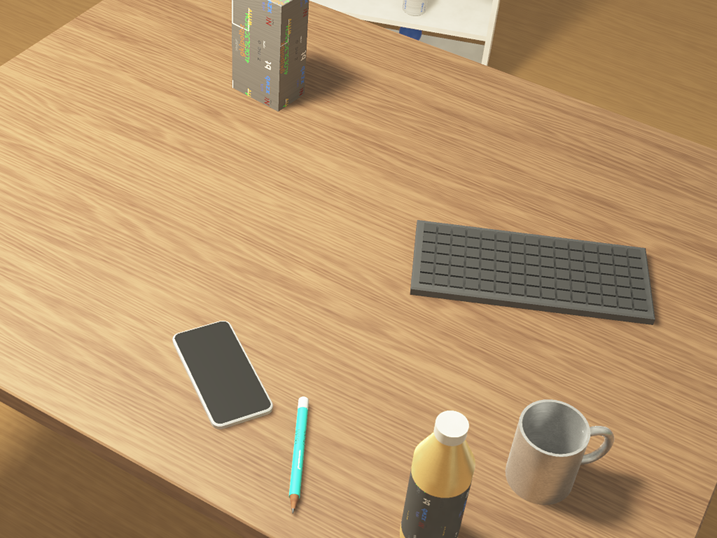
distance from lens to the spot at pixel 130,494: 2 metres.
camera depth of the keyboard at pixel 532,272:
1.35 metres.
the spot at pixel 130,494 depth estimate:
2 metres.
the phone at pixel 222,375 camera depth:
1.2 metres.
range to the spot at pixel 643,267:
1.37 metres.
